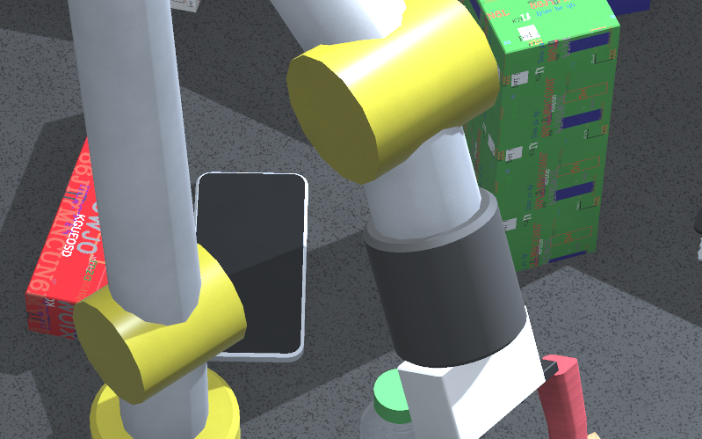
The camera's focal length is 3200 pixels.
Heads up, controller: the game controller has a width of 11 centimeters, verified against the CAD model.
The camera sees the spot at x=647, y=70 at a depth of 216 centimeters.
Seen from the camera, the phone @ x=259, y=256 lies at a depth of 204 centimeters.
